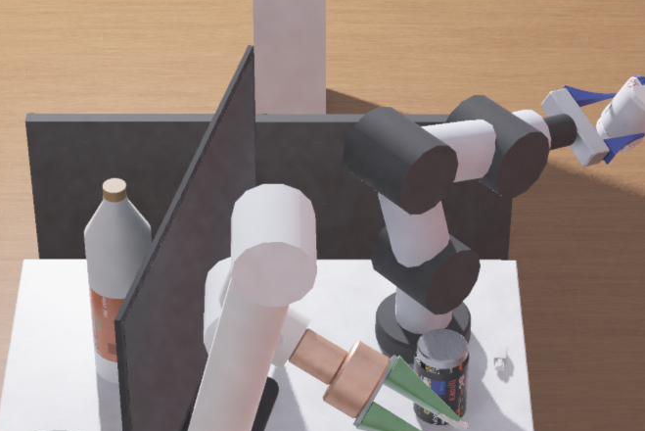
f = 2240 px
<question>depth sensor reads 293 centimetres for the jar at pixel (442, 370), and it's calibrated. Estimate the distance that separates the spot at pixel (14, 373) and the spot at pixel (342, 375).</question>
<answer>73 centimetres</answer>
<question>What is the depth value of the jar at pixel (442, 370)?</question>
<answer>293 centimetres</answer>
